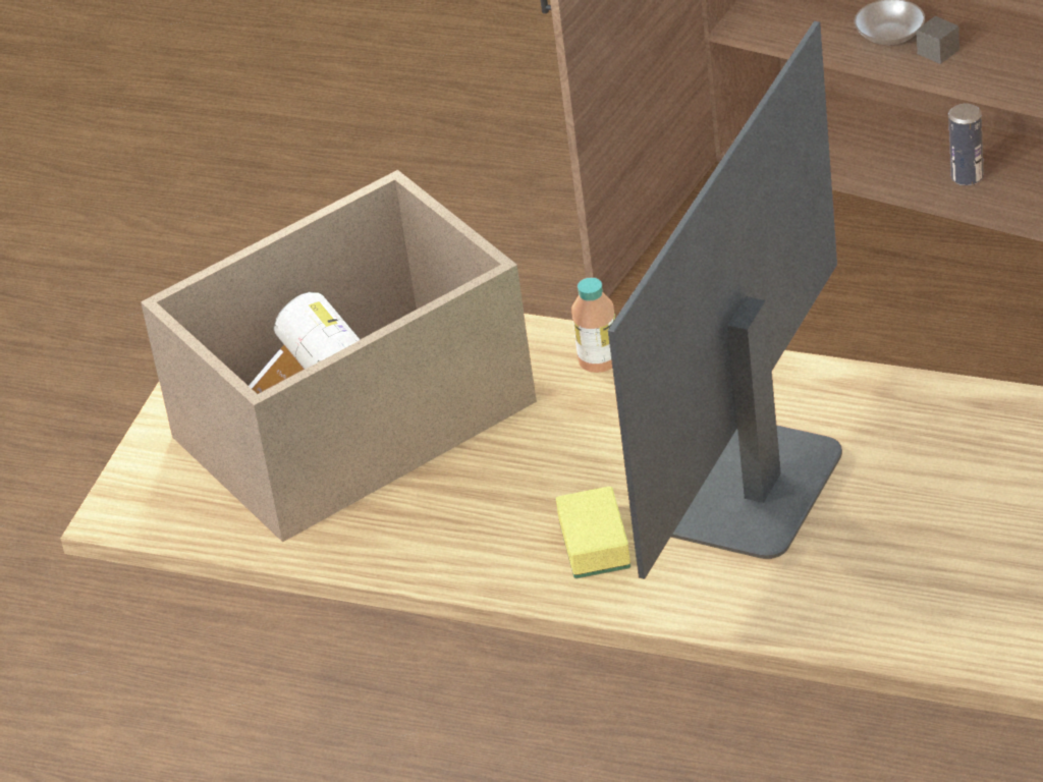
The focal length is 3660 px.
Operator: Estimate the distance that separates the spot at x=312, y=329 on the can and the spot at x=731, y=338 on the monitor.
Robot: Looks like 0.54 m.
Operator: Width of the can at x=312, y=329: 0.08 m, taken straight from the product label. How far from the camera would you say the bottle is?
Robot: That's 4.98 m.
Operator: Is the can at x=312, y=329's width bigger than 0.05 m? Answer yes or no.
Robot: Yes
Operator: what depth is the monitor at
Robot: That's 4.61 m.
